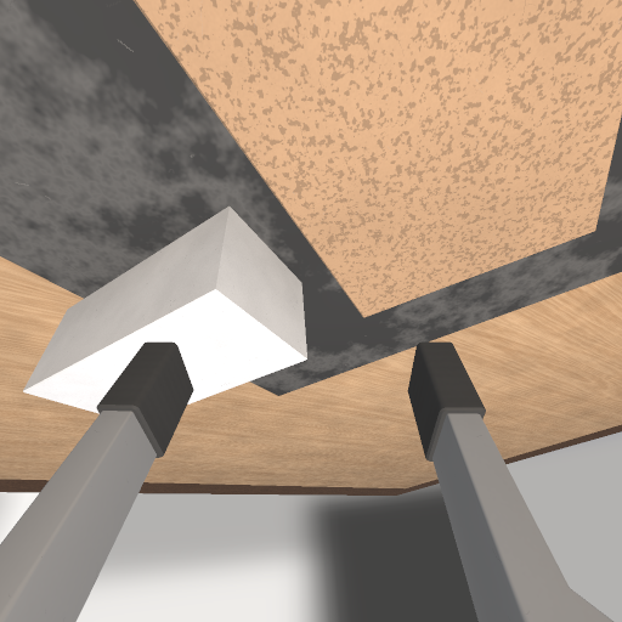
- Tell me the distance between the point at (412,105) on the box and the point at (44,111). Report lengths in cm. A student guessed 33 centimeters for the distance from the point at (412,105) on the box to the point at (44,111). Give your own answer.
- roughly 14 centimeters
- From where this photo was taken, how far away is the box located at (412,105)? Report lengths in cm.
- roughly 9 centimeters
